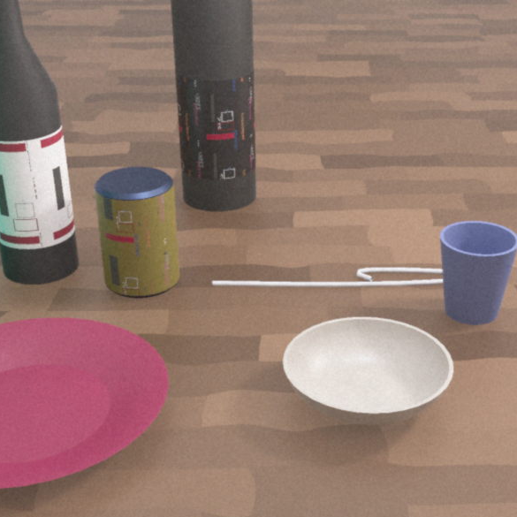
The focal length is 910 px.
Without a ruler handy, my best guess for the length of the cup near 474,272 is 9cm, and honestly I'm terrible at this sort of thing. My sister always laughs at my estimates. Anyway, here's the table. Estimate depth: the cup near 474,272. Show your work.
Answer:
Real size ≈ 9.7 cm
Opposite edges: (479, 222), (479, 324)
Size in pixels = 324 - 222 = 102 px
Distance = focal length · real size / size in pixels = 910 · 9.7 / 102 = 86.5 cm
